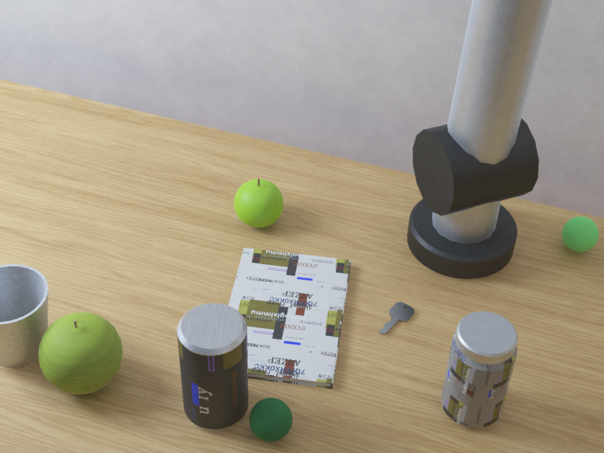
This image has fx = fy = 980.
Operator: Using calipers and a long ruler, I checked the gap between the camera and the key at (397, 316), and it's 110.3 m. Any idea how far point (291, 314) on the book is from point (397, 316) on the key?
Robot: Around 11.9 cm, point to point.
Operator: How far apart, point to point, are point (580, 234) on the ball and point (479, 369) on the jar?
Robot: Estimated: 31.3 cm.
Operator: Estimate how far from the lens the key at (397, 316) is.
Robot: It looks closer to 110.3 cm, so I'd double-check that 110.3 m.
